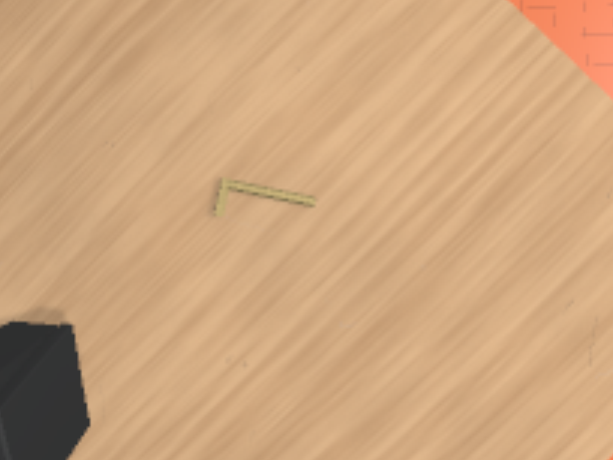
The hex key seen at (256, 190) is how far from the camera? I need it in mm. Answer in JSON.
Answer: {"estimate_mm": 298}
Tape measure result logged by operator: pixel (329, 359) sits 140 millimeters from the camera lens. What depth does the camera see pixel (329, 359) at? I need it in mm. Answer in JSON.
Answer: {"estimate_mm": 140}
